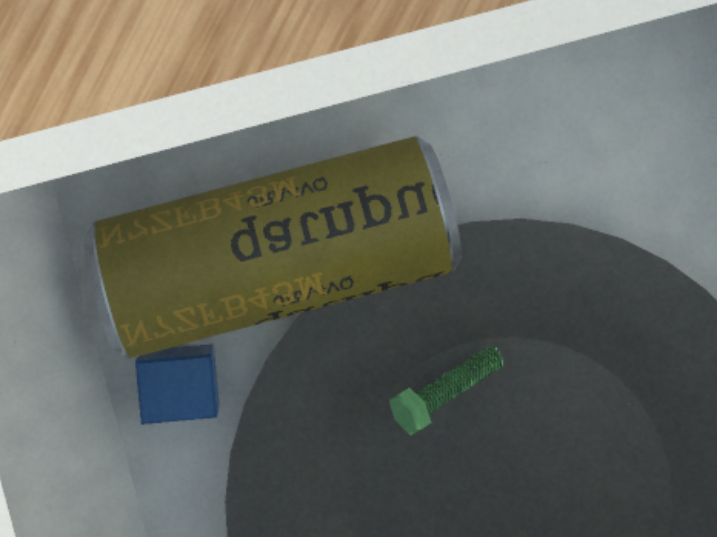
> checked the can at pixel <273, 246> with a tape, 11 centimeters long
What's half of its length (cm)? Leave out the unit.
5.5
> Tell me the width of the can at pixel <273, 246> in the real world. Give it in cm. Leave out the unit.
4.3
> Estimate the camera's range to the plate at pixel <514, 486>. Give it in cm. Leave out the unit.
50.6
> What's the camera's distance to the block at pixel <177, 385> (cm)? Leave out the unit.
48.6
